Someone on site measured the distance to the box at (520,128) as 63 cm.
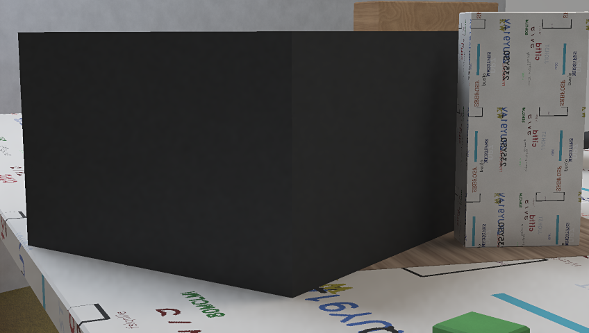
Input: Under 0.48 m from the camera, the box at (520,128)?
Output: No.
